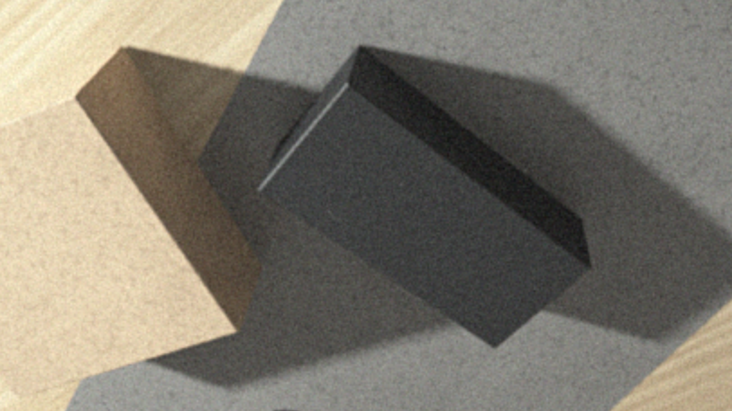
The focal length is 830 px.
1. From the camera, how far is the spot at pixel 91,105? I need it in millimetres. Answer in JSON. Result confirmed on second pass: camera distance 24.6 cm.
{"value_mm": 246}
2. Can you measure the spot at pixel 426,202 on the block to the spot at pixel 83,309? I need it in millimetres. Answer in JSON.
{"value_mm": 121}
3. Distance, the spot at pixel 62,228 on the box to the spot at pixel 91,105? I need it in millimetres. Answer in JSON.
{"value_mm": 44}
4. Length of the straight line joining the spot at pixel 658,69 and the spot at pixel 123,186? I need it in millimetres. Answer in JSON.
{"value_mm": 168}
